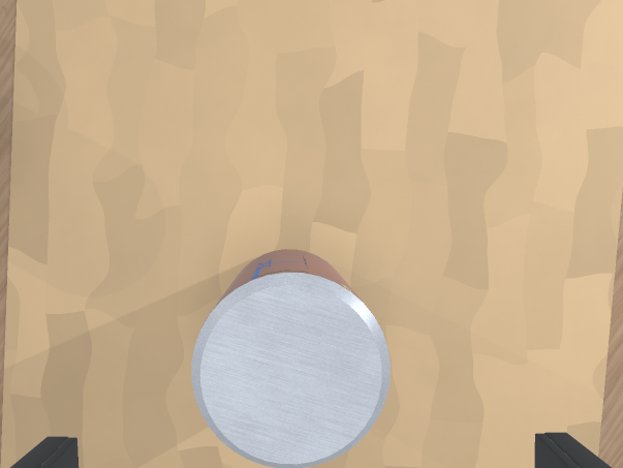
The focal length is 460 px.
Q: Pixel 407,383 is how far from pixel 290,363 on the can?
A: I'd say 141 millimeters.
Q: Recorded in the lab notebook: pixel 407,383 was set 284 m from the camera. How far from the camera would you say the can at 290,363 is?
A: Looks like 168 millimeters.
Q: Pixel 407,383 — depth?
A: 284 m can't be right. It looks like about 284 millimeters.
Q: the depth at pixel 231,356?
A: I'd say 166 millimeters.
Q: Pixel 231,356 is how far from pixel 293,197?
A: About 128 millimeters, straight-line.
